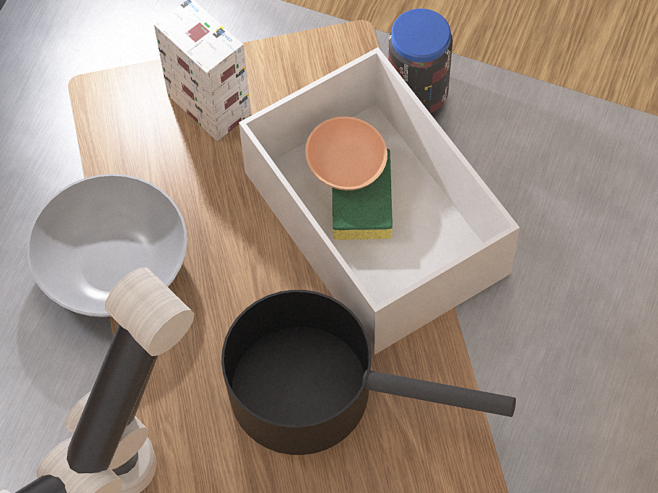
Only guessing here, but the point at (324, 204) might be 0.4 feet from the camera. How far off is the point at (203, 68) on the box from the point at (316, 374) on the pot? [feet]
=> 1.3 feet
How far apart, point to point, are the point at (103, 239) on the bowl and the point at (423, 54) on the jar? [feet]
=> 1.5 feet
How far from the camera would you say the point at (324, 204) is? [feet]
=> 6.7 feet
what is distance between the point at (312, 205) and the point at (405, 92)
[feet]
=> 0.6 feet
